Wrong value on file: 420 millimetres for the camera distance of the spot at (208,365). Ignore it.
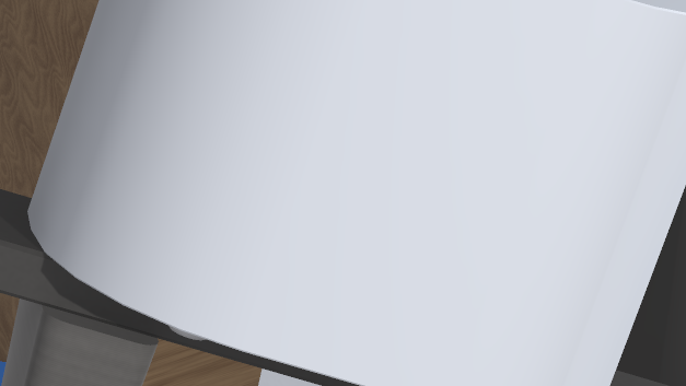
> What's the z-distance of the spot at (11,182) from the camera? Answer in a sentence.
That's 978 millimetres.
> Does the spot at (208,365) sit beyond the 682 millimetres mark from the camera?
Yes
